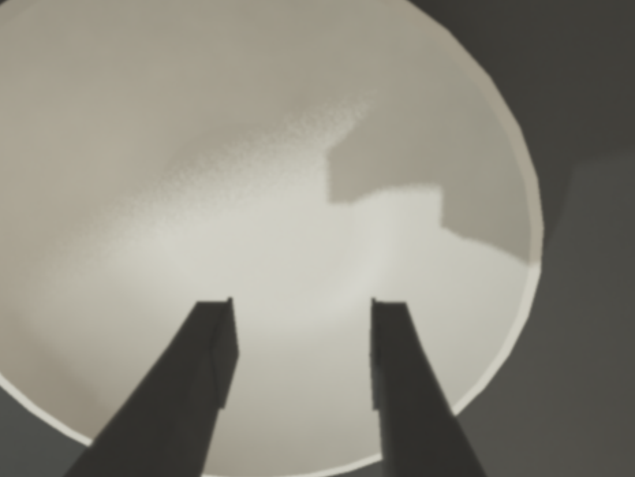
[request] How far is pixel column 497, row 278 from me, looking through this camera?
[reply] 152 millimeters.
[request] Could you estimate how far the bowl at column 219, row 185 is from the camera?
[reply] 173 millimeters.
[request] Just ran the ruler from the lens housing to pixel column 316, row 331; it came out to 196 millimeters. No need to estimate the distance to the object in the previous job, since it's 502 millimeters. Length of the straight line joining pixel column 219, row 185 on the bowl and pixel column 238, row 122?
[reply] 22 millimeters.
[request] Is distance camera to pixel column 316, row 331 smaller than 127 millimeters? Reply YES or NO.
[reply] NO.
